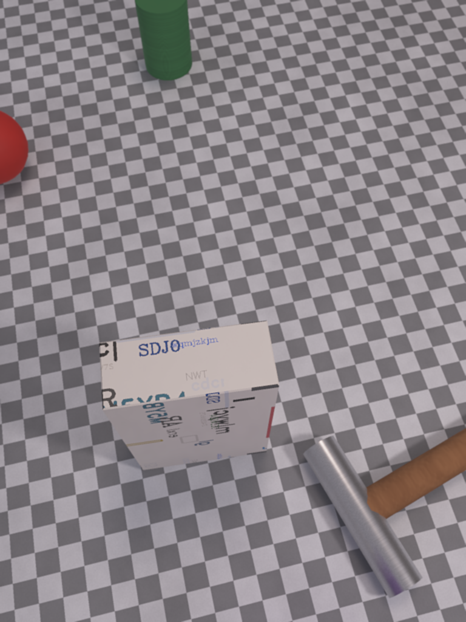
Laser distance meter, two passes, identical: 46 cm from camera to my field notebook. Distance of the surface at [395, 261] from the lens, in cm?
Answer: Close to 53.6 cm.
